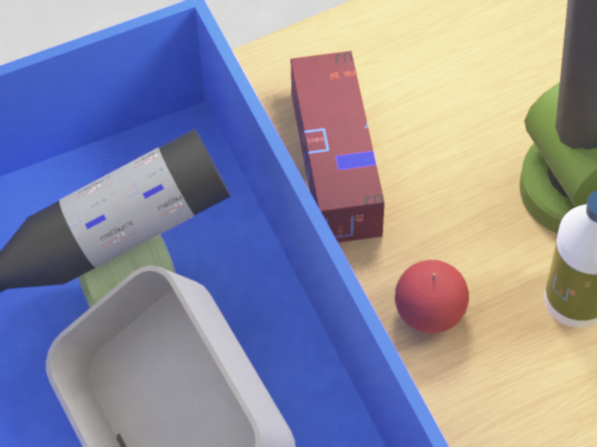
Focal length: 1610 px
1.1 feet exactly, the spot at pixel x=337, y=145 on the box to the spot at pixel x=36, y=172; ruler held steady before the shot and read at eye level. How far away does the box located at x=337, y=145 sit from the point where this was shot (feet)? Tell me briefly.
The camera is 5.6 feet from the box located at x=337, y=145.

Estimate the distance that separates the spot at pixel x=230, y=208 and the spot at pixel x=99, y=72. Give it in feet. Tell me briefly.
It comes to 0.7 feet.

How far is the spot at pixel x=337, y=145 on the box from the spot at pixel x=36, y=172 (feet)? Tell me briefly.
1.1 feet, going by the figure you gave.

